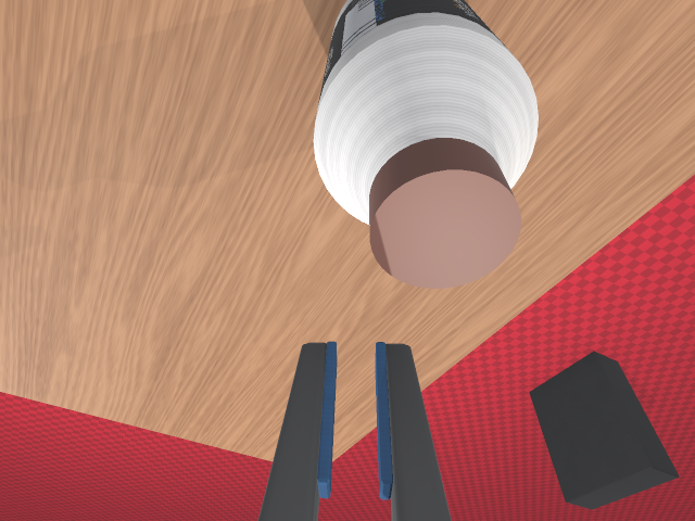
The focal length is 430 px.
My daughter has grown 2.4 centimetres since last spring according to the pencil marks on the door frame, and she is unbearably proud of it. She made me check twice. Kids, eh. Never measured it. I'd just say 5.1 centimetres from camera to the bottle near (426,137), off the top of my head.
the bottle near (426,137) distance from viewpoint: 8.9 centimetres
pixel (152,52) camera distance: 18.5 centimetres
